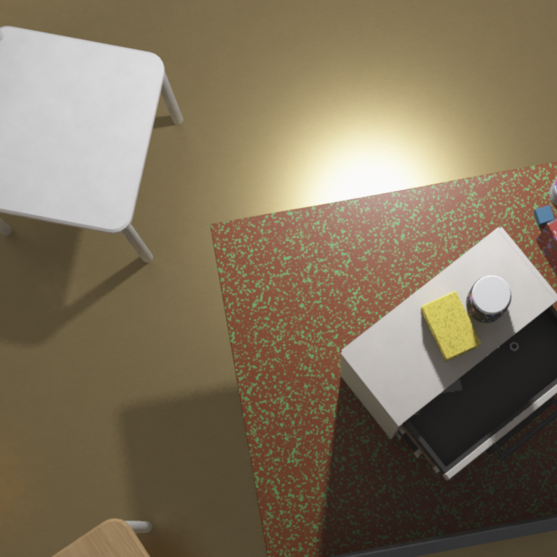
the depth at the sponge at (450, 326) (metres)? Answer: The camera is 2.62m from the sponge at (450, 326).
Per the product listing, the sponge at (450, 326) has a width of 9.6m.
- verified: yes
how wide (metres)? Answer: About 0.07m, going by the photo. Is 9.6m a typo?
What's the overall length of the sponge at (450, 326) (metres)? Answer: My estimate is 0.11m.
